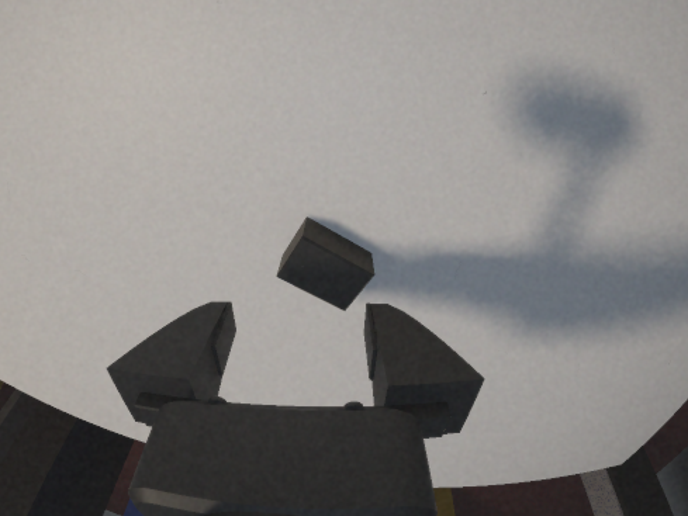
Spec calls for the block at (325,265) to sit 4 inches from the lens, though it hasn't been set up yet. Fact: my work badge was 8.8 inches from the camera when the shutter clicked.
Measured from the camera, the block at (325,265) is 6 inches away.
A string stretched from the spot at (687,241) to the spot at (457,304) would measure 8 inches.
